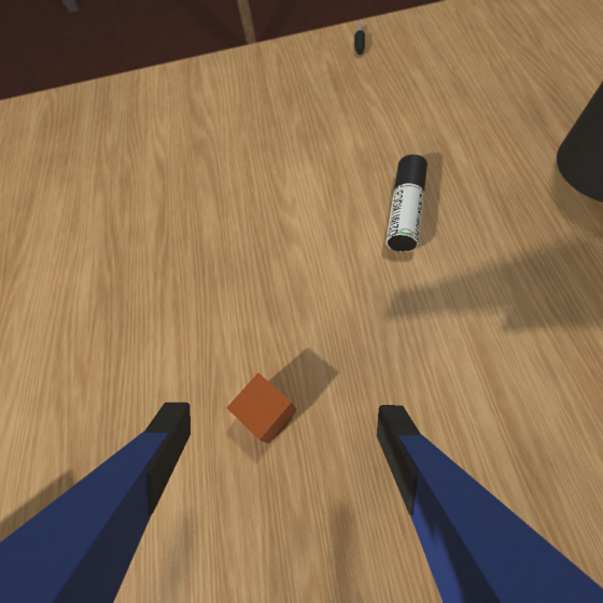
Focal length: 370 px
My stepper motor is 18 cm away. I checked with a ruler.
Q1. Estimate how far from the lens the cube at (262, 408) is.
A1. Roughly 19.4 cm.

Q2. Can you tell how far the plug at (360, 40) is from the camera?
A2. Estimated at 34.2 cm.

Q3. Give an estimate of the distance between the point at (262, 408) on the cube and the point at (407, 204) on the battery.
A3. Estimated: 16 cm.

